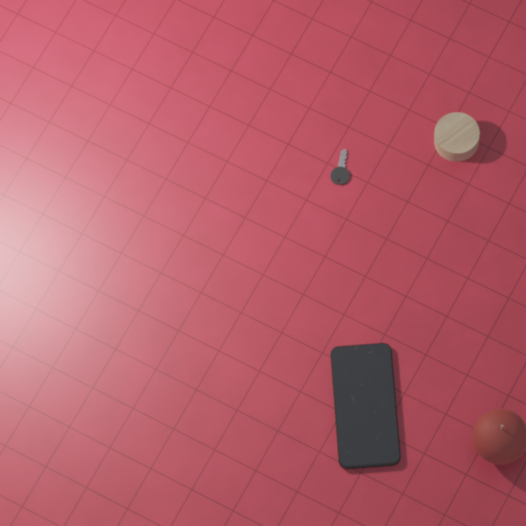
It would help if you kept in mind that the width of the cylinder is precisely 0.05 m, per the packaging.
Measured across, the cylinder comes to 0.05 m.
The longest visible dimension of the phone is 0.14 m.
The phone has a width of 0.07 m.
